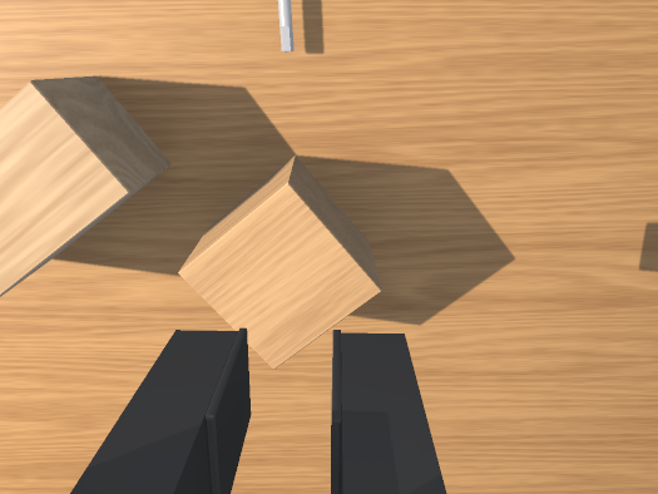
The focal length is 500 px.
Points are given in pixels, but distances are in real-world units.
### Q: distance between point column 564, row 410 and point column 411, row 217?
Around 15 cm

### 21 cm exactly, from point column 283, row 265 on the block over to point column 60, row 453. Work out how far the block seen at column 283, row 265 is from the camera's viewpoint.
Around 20 cm

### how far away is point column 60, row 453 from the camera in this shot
Around 30 cm

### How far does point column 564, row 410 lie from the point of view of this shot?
Around 29 cm

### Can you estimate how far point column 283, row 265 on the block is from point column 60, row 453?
21 cm

